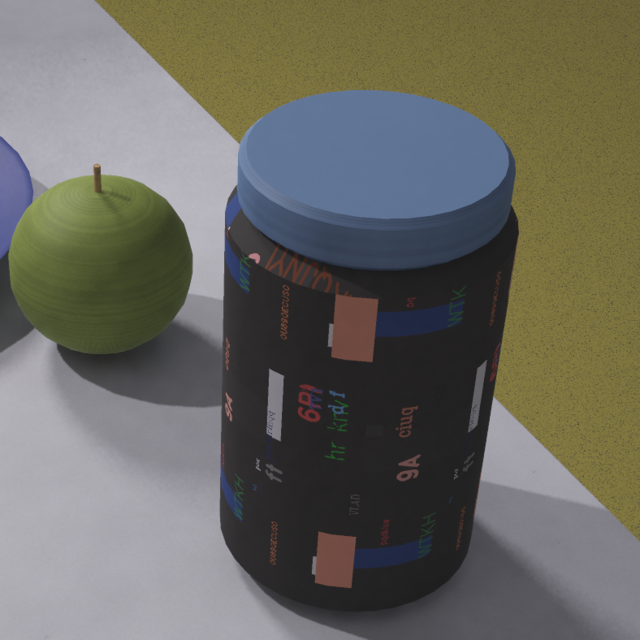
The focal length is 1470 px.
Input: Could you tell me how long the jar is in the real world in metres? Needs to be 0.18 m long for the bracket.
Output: 0.149 m, roughly.
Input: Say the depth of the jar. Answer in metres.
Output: 0.368 m, roughly.
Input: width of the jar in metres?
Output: It's about 0.075 m across.
